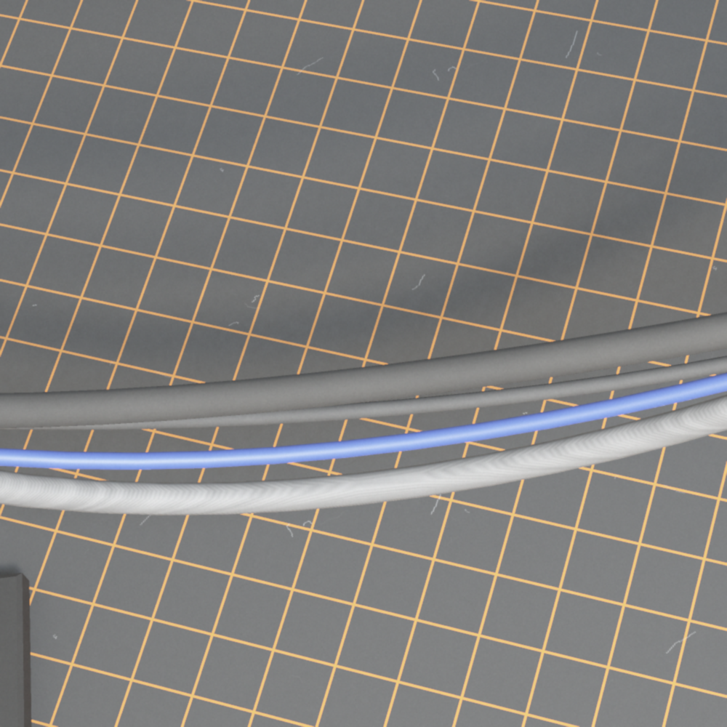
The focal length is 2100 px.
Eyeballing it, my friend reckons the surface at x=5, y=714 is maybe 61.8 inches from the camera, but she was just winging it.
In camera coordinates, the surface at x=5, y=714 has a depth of 33.5 inches.
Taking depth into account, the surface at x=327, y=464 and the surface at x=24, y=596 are 5.4 inches apart.
